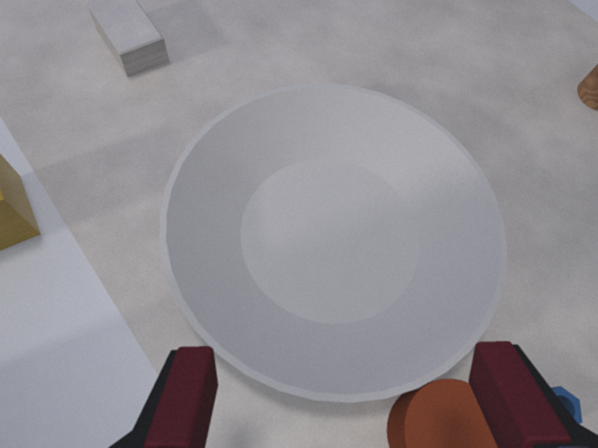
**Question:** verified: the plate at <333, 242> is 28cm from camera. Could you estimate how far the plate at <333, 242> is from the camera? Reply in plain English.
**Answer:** 28cm, going by the figure you gave.

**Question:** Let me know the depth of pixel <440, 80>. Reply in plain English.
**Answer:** It's 35.4cm away.

